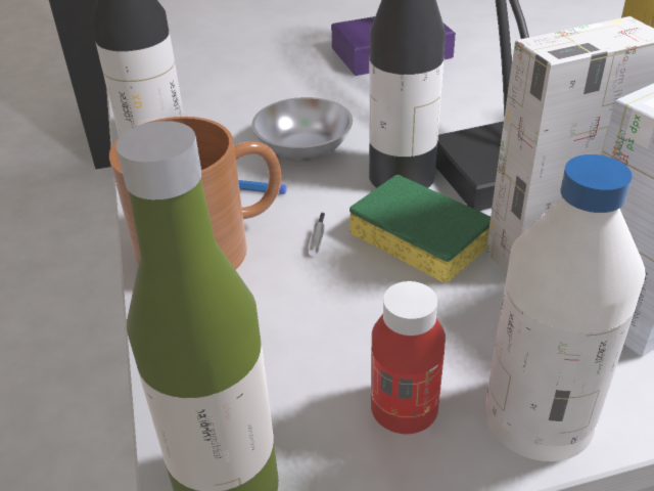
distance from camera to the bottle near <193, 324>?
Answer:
Roughly 0.309 m
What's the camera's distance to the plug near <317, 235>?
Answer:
Roughly 0.587 m
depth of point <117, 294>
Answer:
Roughly 1.588 m
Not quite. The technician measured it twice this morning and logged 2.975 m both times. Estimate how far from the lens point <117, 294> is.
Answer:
2.975 m
